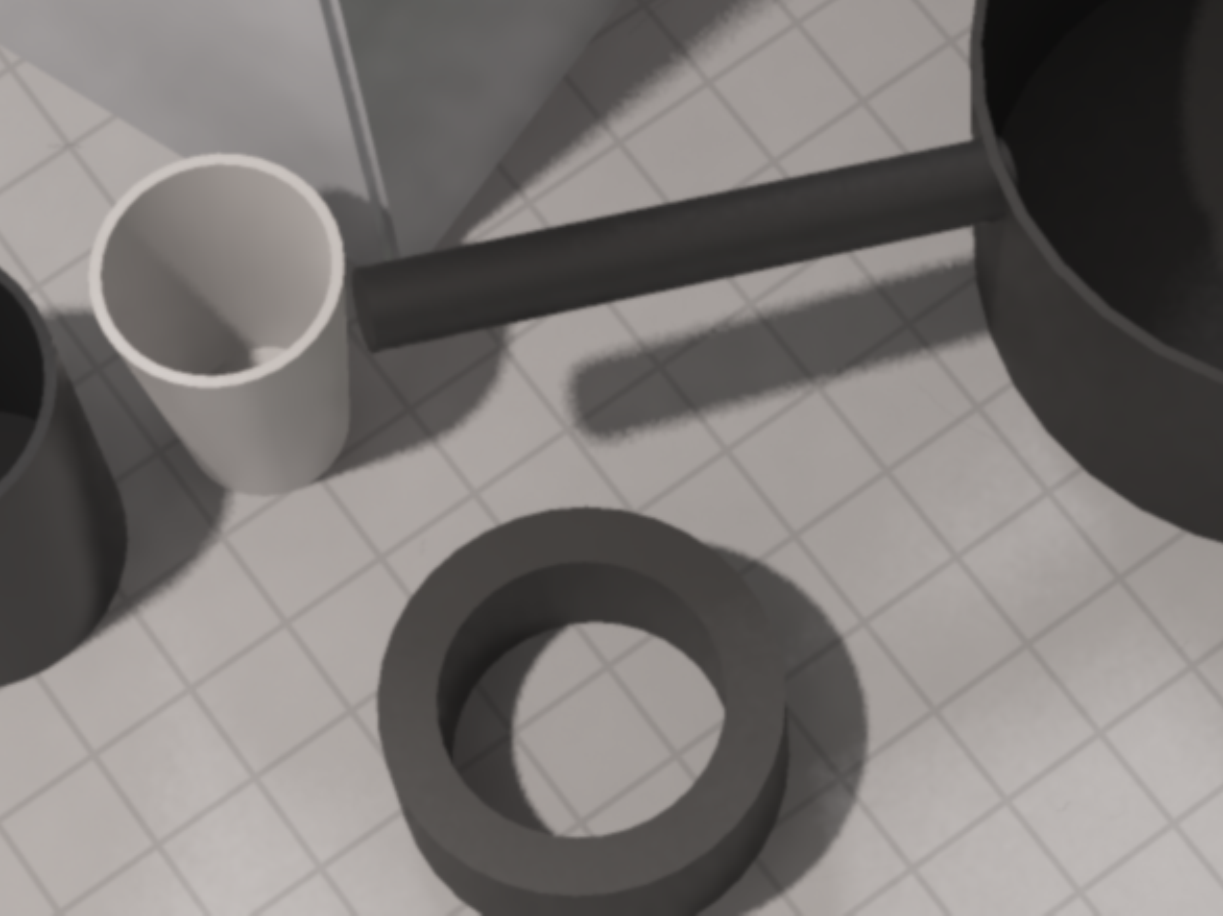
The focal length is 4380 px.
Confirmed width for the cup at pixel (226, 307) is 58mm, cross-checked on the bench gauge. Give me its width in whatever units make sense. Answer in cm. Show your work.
Real size ≈ 5.8 cm (as stated)
So the width is 5.8 cm.
